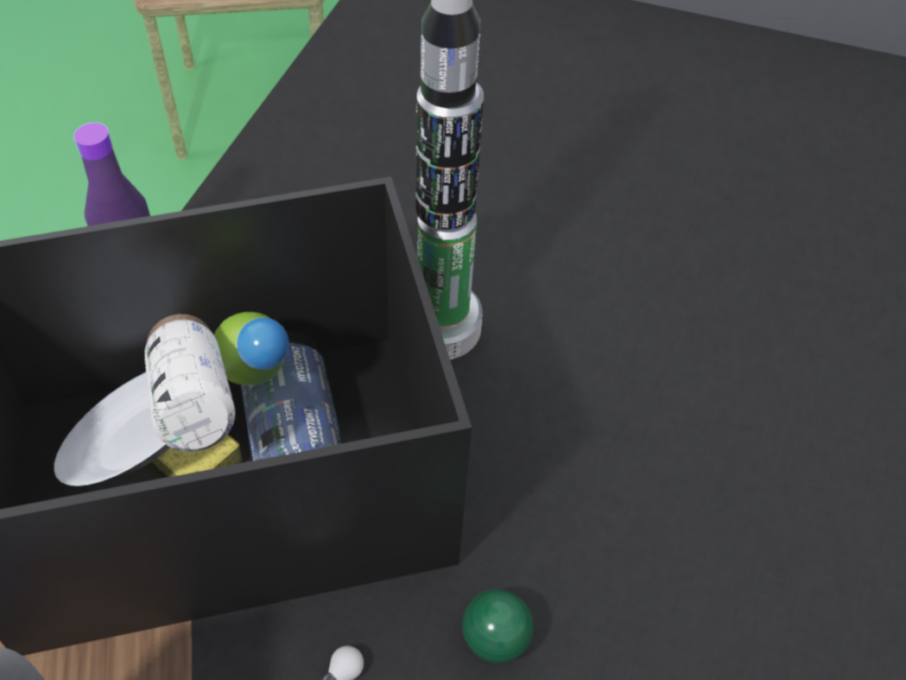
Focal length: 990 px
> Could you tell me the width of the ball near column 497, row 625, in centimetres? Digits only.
5.5
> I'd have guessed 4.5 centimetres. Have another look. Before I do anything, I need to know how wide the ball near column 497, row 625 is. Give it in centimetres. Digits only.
5.5
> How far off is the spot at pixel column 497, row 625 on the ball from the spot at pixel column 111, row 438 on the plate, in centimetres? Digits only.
38.3
